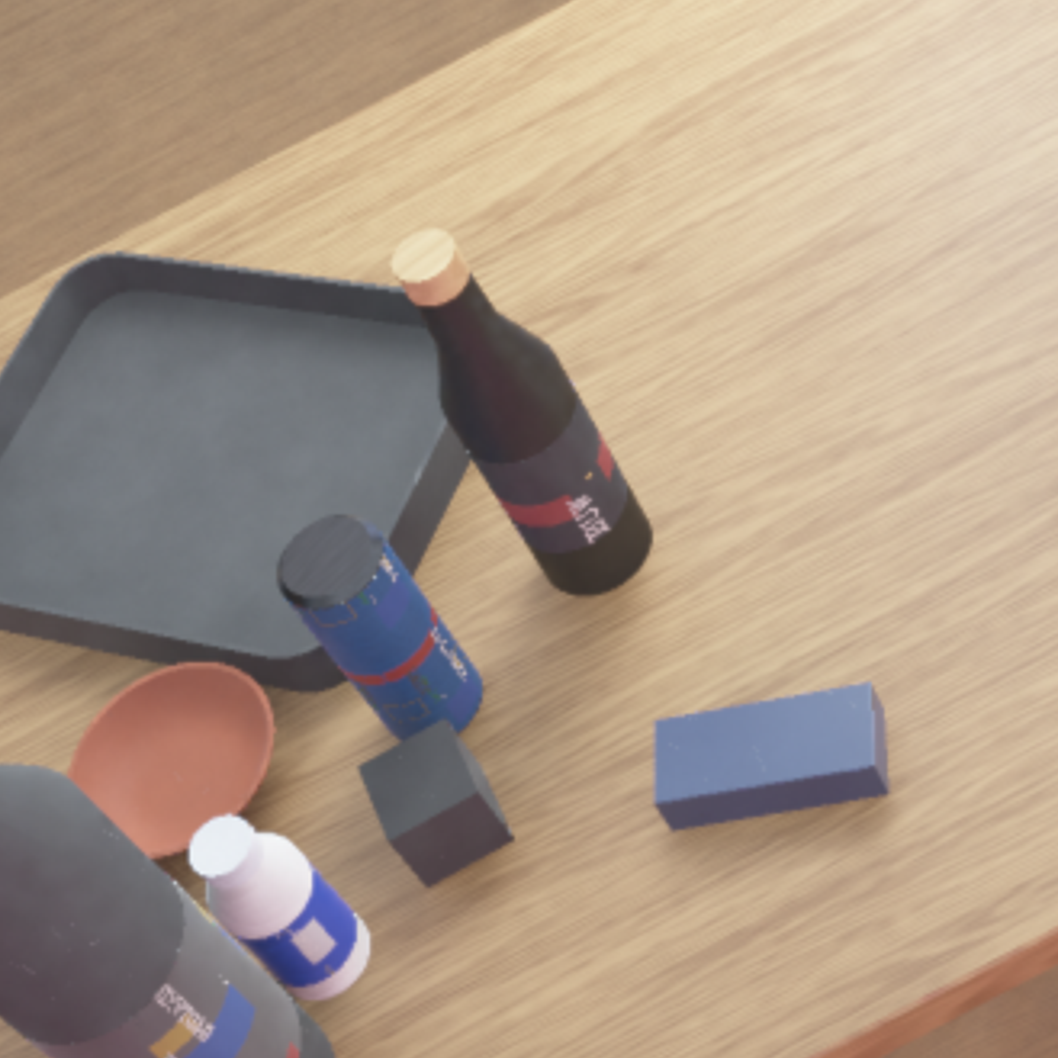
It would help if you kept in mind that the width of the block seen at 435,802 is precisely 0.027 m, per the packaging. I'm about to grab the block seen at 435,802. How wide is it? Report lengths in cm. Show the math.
Physical size ≈ 2.7 cm (given)
Answer: 2.7 cm
